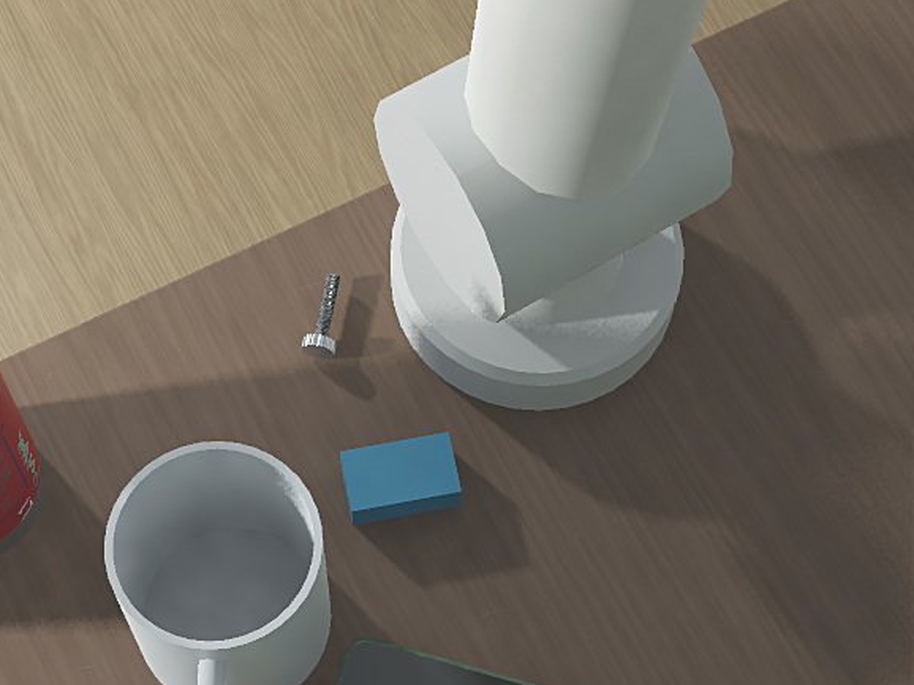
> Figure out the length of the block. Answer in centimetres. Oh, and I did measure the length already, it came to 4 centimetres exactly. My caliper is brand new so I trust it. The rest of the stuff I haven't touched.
4 centimetres
